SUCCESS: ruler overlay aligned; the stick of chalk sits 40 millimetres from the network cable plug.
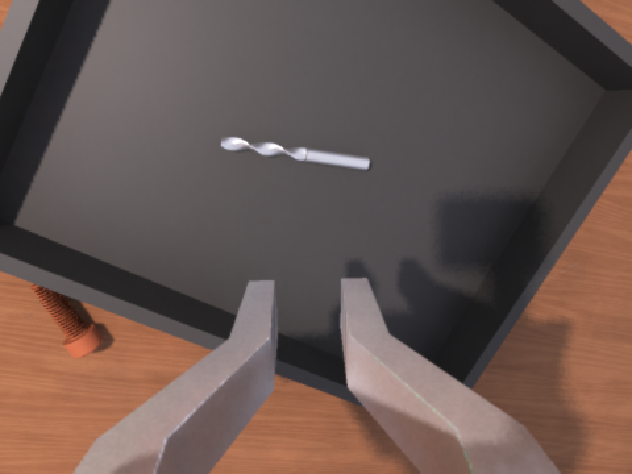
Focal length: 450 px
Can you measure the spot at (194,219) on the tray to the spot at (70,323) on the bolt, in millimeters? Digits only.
75
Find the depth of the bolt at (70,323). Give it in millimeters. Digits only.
211
